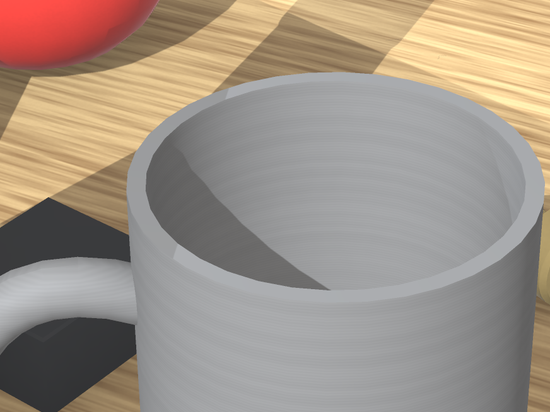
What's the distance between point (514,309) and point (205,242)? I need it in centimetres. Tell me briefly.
6.4 cm or so.
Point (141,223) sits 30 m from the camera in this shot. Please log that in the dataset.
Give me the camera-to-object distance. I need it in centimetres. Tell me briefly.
It looks closer to 29.9 cm, so I'd double-check that 30 m.
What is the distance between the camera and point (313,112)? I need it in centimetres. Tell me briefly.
Close to 33.8 cm.
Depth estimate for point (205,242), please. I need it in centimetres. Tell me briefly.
34.2 cm from the camera.
